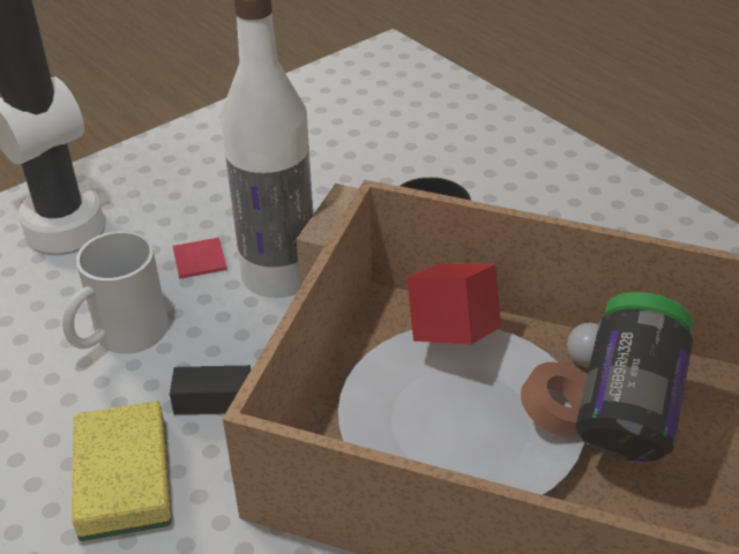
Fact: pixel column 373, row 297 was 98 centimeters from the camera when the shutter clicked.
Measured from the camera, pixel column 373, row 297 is 98 centimeters away.
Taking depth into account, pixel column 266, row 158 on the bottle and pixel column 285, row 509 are 30 centimeters apart.
